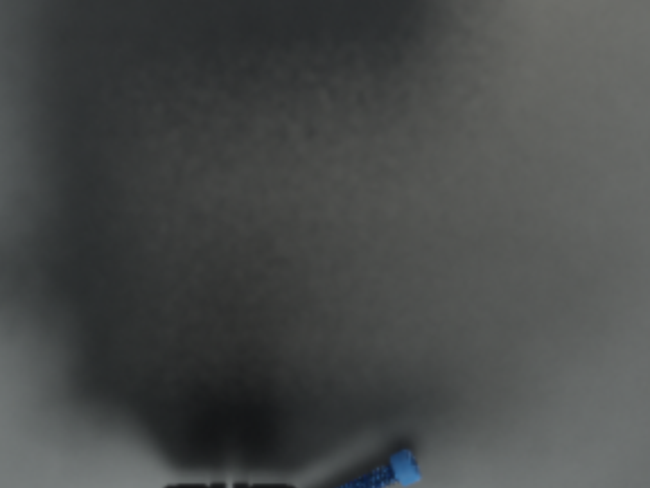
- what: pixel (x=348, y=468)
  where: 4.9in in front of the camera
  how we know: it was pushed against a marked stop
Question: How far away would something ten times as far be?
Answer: 49in.

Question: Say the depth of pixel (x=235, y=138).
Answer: About 4.1in.

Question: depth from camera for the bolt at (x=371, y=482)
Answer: About 4.8in.

